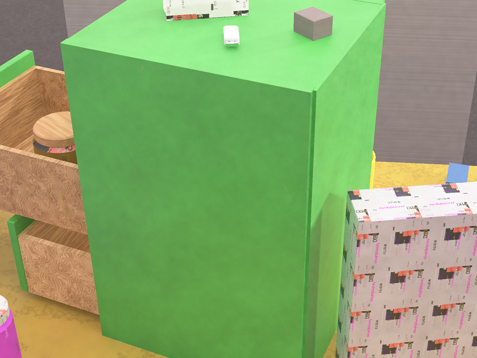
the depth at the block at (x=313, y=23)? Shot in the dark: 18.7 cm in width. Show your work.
Real size ~ 4.4 cm
Endpoints: (293, 22), (332, 24)
Size in the image = sqrt((332 - 293)**2 + (24 - 22)**2) = 39 px
Focal length ~ 800 px
Distance = focal length * real size / size in the image = 800 * 4.4 / 39 = 90.3 cm
